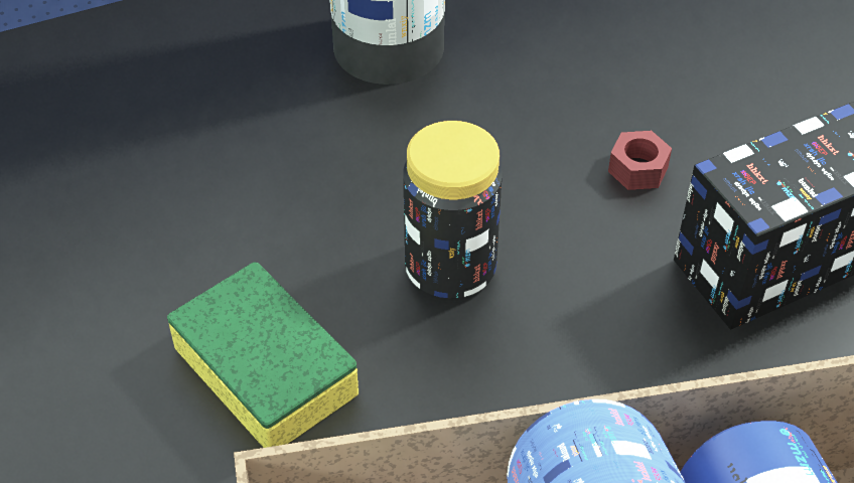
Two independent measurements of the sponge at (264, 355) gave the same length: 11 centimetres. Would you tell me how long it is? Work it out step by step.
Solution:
True size ≈ 11.0 cm, as given
There's nothing to calculate: the length is 11.0 cm.
